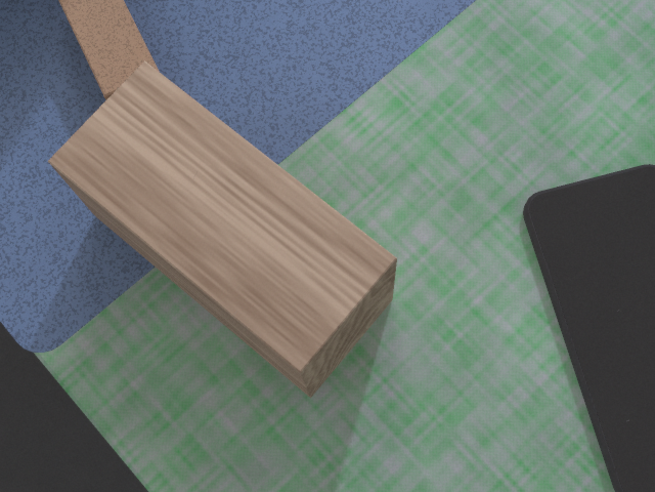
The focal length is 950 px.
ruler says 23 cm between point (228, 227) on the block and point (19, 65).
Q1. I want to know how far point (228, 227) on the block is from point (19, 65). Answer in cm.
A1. 23 cm

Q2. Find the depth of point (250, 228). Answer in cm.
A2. 48.5 cm

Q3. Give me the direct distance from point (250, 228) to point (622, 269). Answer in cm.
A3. 22.5 cm

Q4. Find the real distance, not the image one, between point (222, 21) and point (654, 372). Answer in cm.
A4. 34.7 cm

